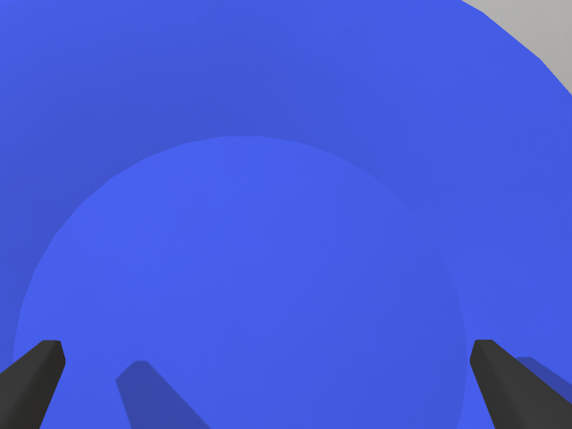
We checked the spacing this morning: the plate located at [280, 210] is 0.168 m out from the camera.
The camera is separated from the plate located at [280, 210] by 0.168 m.
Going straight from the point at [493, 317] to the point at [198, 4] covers 0.134 m.
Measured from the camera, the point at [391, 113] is 0.164 m away.
